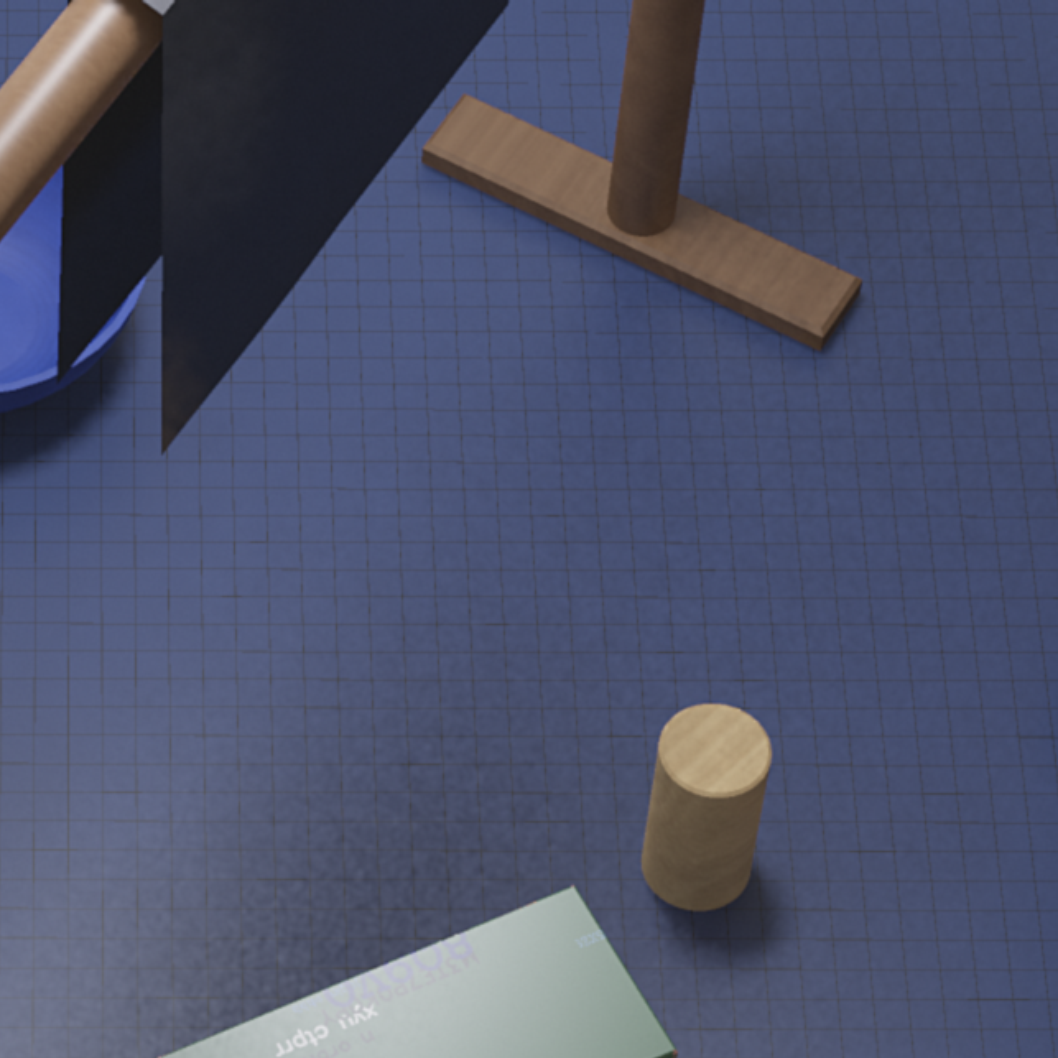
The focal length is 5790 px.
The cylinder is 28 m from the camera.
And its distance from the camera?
I think there's been a mix-up: it looks like 1.8 m, not 28 m.
